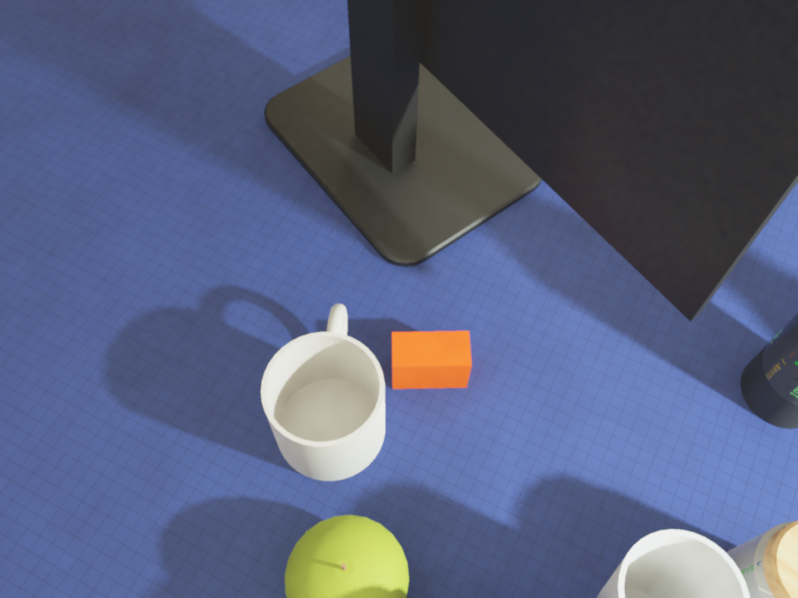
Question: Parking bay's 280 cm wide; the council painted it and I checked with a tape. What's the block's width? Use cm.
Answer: About 6 cm.

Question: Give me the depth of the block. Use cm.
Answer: About 56 cm.

